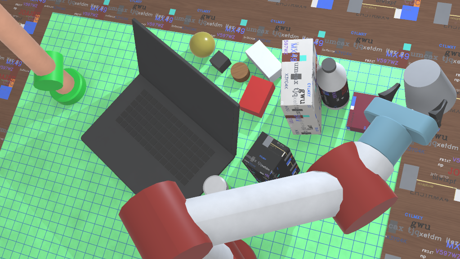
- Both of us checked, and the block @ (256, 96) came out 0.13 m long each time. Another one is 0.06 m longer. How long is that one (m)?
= 0.19
